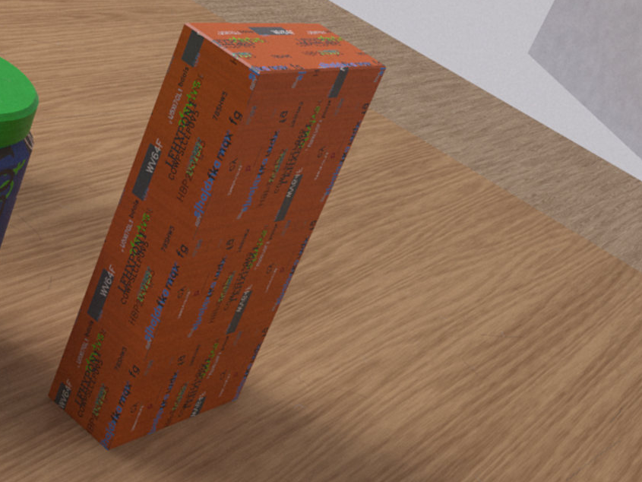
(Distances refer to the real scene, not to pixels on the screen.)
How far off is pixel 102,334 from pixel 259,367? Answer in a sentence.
The straight-line distance between pixel 259,367 and pixel 102,334 is 12.6 cm.
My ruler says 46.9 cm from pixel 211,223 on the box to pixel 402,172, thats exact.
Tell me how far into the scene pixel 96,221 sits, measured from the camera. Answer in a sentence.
Seen from the camera, pixel 96,221 lies at a depth of 66.2 cm.
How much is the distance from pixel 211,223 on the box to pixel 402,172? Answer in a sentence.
From pixel 211,223 on the box to pixel 402,172 it is 46.9 cm.
